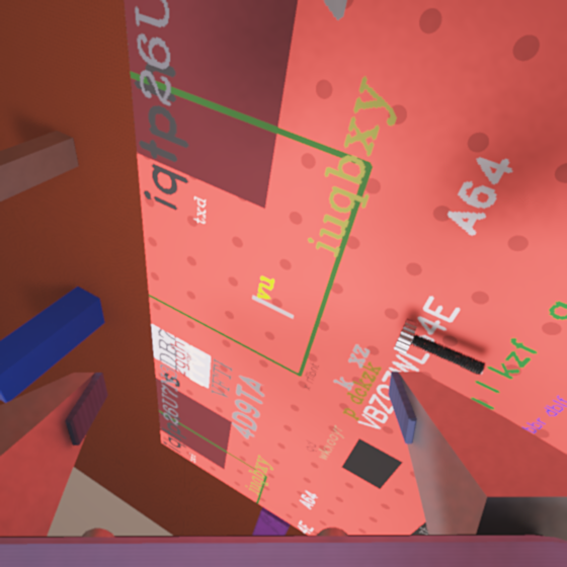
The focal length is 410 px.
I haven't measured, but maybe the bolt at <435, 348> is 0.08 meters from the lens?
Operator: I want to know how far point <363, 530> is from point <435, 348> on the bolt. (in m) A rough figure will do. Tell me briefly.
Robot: Around 0.21 meters, point to point.
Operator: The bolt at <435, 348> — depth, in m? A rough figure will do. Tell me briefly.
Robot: Roughly 0.17 meters from the viewpoint.
